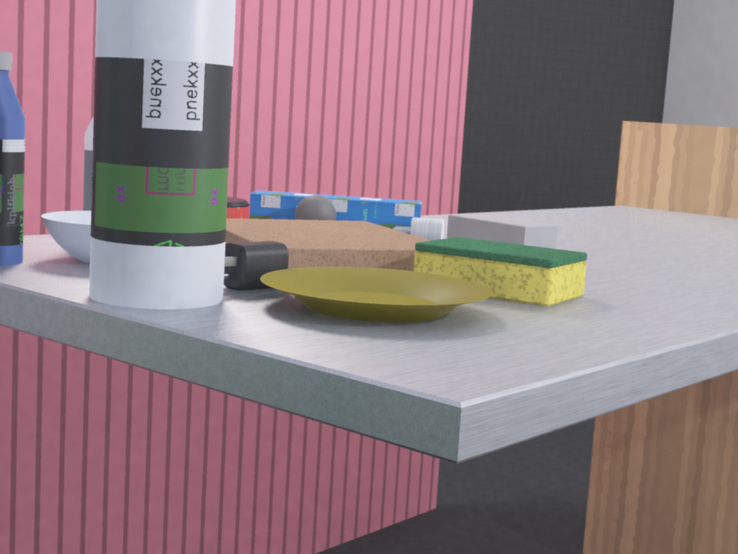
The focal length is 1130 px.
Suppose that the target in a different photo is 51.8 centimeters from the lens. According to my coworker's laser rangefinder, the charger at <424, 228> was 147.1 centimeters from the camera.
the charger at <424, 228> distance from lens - 147.1 centimeters.
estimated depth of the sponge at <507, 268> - 106.1 centimeters.
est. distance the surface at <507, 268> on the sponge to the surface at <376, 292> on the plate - 12.7 centimeters.
